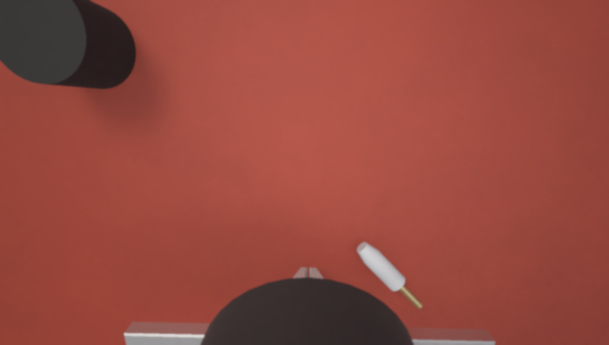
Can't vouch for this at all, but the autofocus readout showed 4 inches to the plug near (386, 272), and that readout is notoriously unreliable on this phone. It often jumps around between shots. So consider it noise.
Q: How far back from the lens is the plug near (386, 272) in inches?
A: Roughly 5.5 inches.
